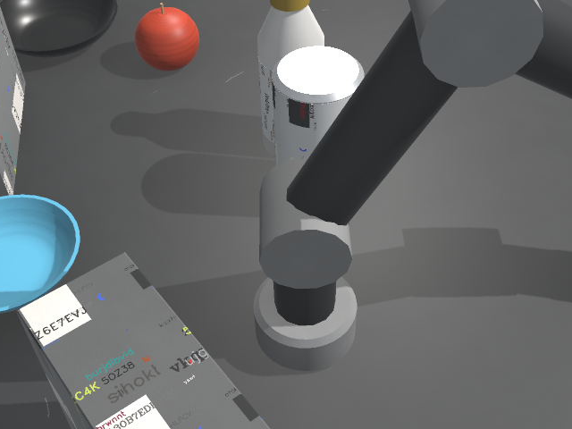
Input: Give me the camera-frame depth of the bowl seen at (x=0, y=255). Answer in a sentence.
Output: The distance between the lens and the bowl seen at (x=0, y=255) is 59 cm.
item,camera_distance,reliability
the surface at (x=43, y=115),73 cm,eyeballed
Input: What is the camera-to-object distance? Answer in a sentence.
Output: The surface at (x=43, y=115) is at a depth of 71 cm.
